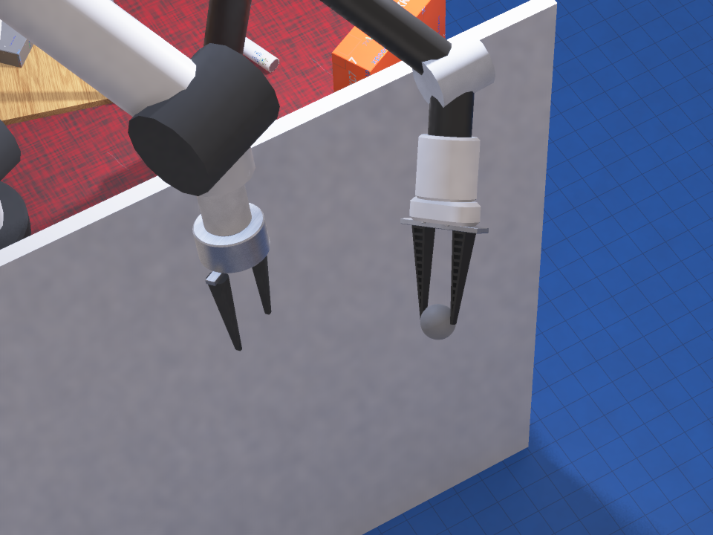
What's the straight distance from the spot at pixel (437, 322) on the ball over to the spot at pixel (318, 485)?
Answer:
0.83 meters
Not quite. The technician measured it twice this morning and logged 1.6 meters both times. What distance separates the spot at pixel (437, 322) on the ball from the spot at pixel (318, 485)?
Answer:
1.6 meters
